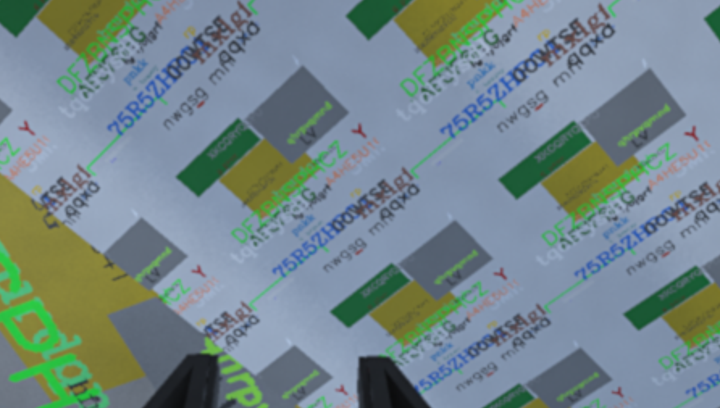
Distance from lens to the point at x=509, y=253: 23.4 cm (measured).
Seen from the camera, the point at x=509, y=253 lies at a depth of 23.4 cm.
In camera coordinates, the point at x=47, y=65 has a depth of 19.8 cm.
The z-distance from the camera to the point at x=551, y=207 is 22.9 cm.
